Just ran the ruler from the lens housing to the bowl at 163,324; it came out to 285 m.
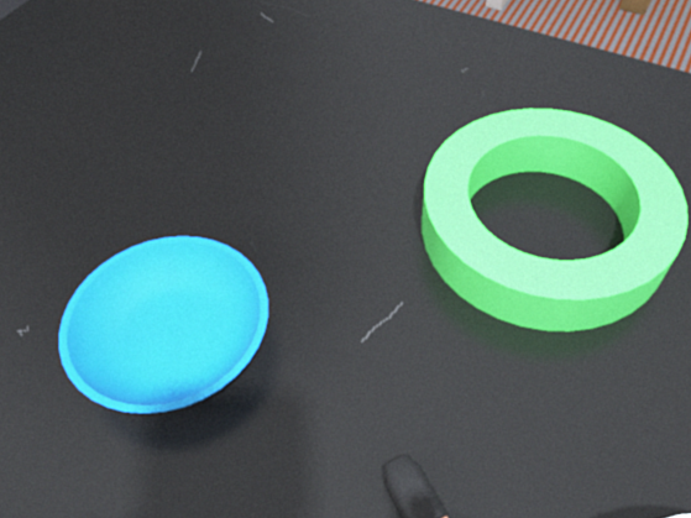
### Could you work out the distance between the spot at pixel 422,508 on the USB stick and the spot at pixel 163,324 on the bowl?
134 mm

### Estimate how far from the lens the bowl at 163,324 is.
285 m can't be right. It looks like about 285 mm.

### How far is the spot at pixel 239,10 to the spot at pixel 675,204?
295 mm

